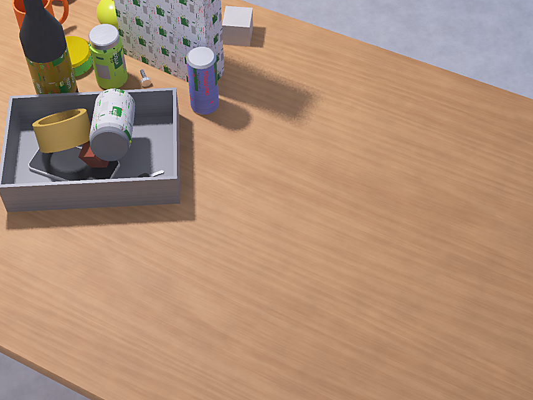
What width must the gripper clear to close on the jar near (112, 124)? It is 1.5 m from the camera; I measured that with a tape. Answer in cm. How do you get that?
Depth ≈ 150.0 cm, as given
Edge pixels: (92, 122), (132, 127)
Apparent span = sqrt((132 - 92)^2 + (127 - 122)^2) = 40 px
Focal length ≈ 900 px
Real span = depth * apparent span / focal length = 150.0 * 40 / 900 = 6.7 cm
